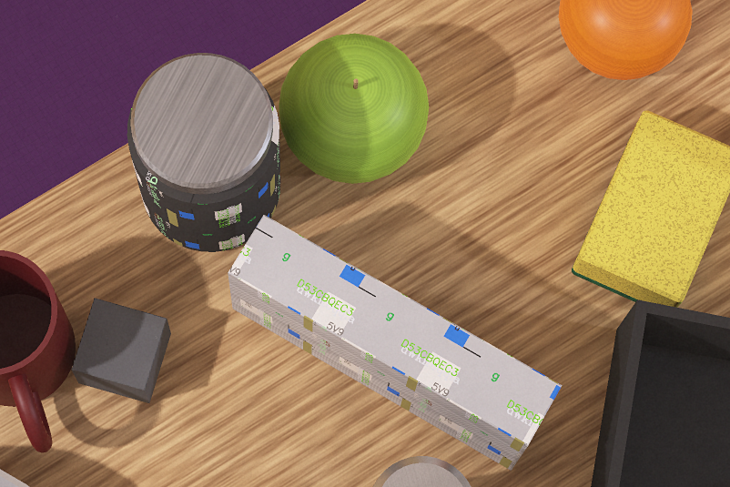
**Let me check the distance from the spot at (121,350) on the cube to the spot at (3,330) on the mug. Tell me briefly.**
Looks like 8.1 centimeters.

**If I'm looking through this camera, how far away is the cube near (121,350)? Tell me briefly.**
Close to 114.3 centimeters.

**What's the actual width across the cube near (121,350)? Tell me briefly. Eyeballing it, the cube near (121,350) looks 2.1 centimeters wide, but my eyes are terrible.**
Just about 4.6 centimeters.

